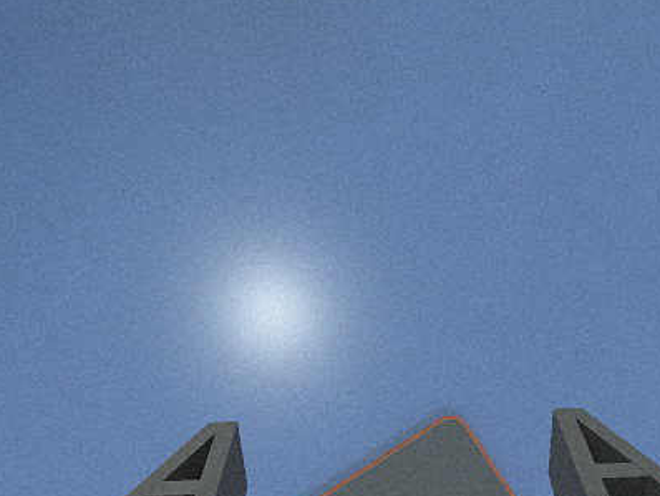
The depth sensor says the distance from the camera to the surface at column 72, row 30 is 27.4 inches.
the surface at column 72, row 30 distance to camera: 27.4 inches.
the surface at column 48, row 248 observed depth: 24.1 inches.
